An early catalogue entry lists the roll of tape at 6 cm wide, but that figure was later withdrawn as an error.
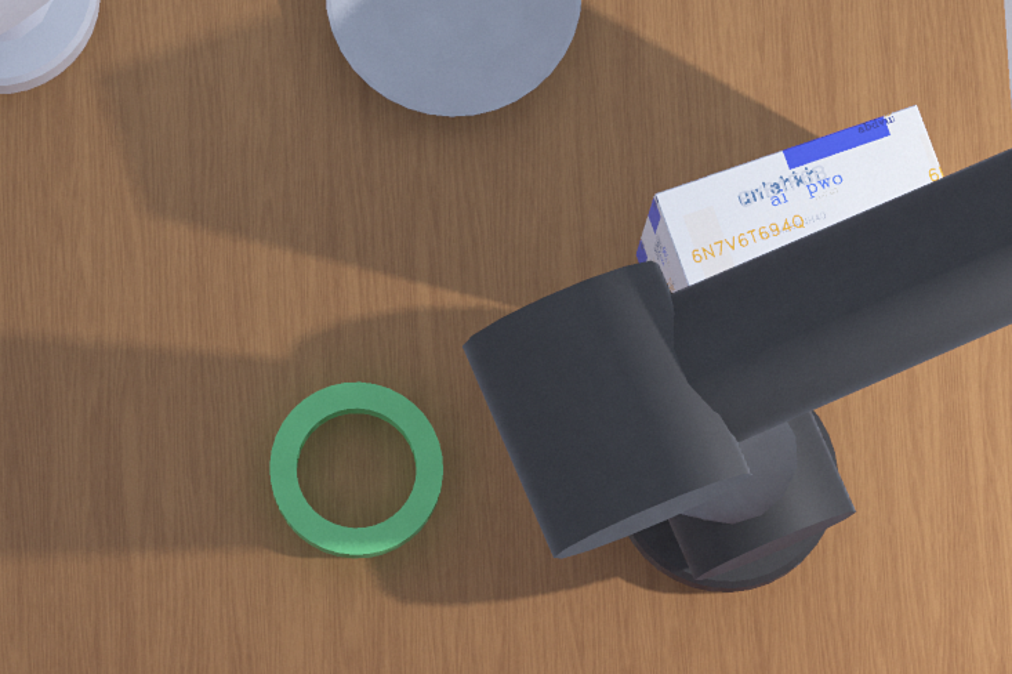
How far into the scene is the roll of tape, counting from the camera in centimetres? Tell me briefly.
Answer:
About 313 cm.
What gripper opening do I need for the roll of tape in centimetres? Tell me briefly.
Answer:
11 cm
